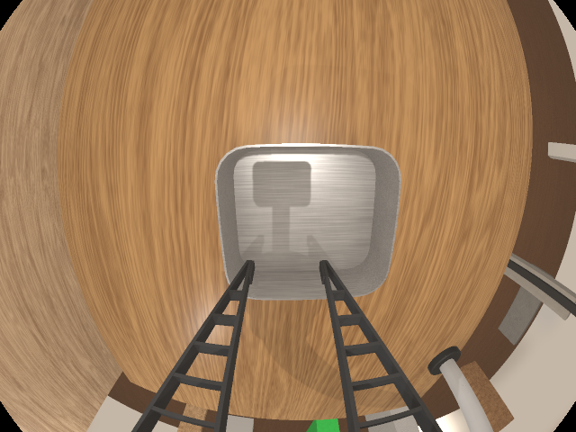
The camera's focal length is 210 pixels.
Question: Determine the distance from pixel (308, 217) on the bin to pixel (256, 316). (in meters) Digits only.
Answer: 0.164

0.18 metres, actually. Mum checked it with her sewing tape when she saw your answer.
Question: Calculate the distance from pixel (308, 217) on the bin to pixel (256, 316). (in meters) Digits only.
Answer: 0.18

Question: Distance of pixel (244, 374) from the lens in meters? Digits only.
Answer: 0.357

